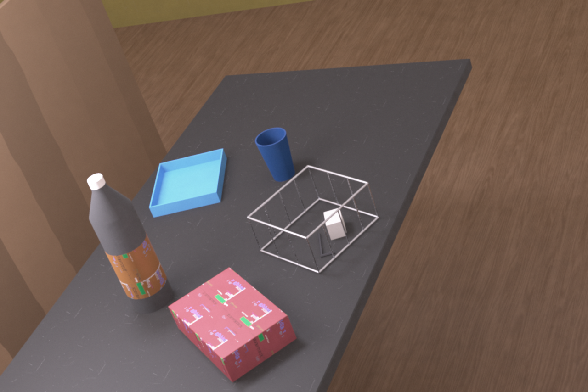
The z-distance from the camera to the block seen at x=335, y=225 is 2.17 metres.
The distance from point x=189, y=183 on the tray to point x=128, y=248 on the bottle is 0.47 metres.
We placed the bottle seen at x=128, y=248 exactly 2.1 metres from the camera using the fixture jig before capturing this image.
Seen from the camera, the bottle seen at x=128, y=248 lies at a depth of 2.1 metres.
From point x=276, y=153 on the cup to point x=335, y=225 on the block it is 0.28 metres.
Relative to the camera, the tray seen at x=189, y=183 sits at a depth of 2.55 metres.
